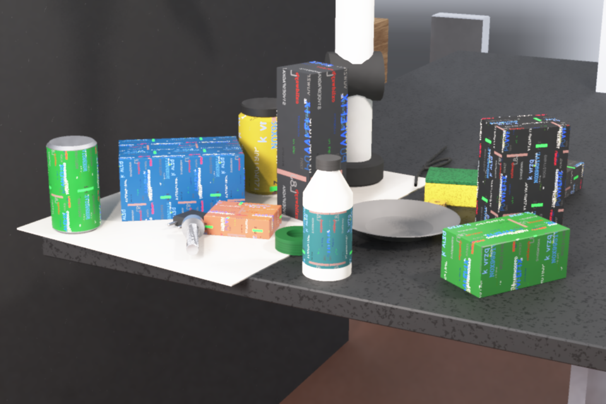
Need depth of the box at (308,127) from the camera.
1.44 meters.
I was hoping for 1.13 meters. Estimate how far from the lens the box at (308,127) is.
1.44 meters.
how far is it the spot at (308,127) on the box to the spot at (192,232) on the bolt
0.22 meters.
